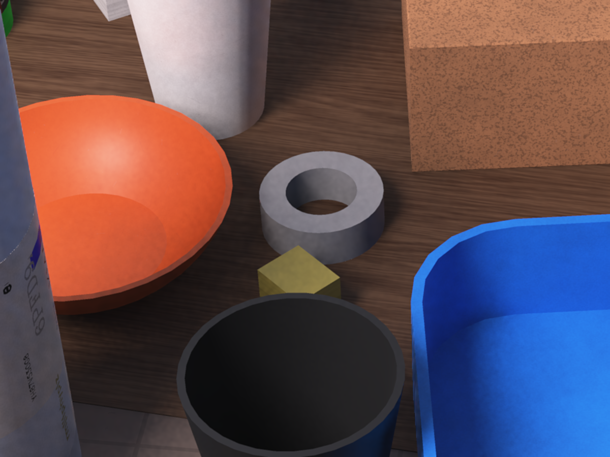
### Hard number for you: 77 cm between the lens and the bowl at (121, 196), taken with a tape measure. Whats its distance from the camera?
77 cm.

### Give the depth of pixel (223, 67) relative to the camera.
77 cm.

